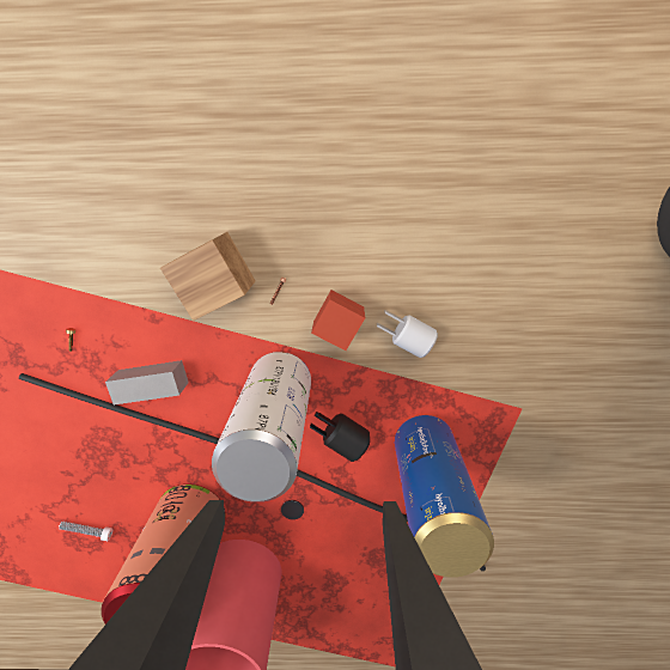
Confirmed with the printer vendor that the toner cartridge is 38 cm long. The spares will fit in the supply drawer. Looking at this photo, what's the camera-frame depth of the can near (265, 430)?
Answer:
28.4 cm
